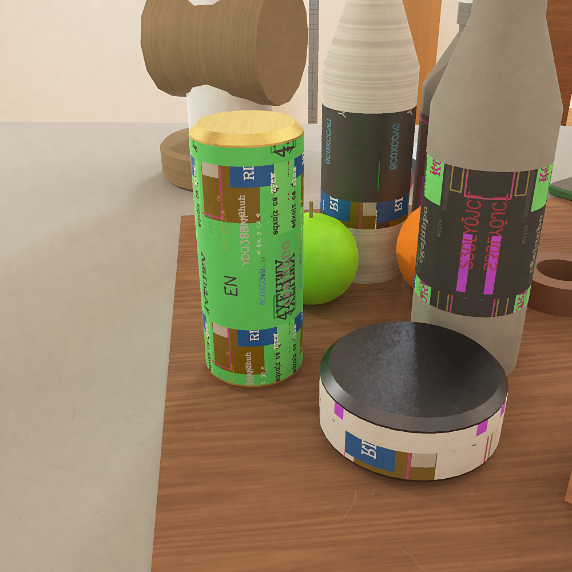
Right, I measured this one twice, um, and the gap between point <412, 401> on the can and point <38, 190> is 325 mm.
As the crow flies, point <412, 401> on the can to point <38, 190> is 325 mm.
